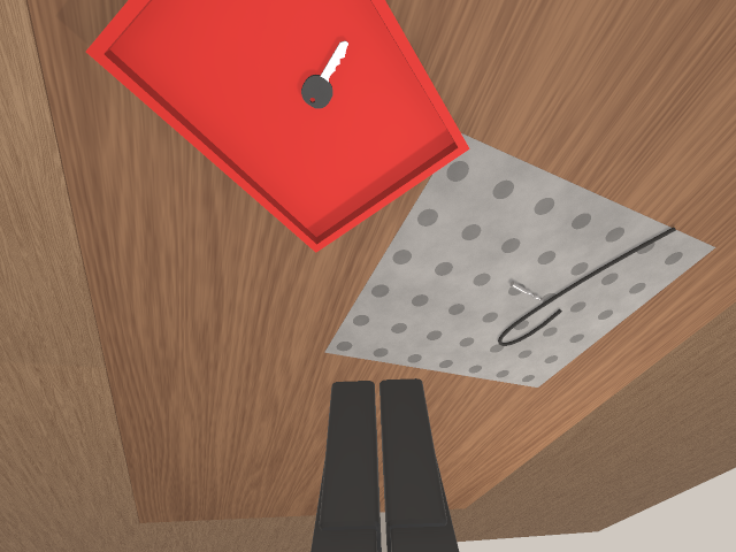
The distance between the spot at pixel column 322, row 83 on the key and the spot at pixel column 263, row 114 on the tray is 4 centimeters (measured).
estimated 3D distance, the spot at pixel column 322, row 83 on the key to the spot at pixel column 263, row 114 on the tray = 4 centimeters
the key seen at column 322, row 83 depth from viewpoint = 22.4 centimeters
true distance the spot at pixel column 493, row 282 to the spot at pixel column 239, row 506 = 60.7 centimeters
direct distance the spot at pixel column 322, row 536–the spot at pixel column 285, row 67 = 23 centimeters
